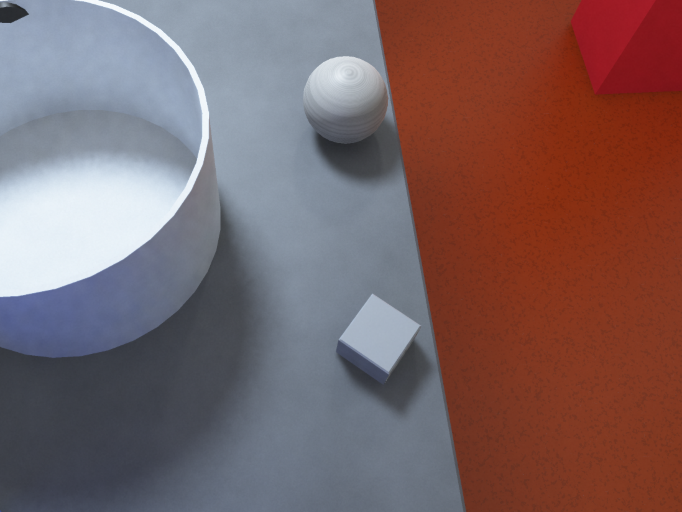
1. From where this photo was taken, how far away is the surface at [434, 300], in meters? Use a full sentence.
The camera sees the surface at [434, 300] at a depth of 1.301 m.
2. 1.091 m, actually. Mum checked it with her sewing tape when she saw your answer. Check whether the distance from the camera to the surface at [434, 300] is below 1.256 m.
yes
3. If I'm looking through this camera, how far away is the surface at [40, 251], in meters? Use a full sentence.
The surface at [40, 251] has a depth from the camera of 0.328 m.
